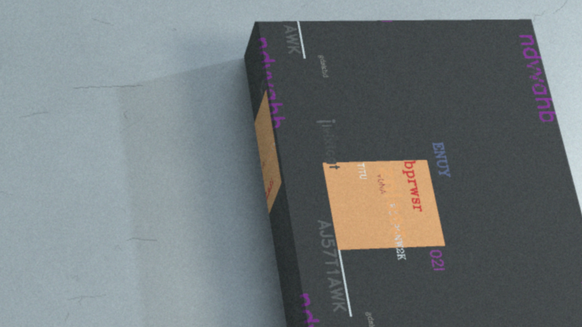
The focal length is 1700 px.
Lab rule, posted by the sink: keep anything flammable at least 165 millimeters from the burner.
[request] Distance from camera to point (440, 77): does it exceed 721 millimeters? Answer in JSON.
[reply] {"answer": false}
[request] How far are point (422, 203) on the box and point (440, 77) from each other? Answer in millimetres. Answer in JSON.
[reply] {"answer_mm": 48}
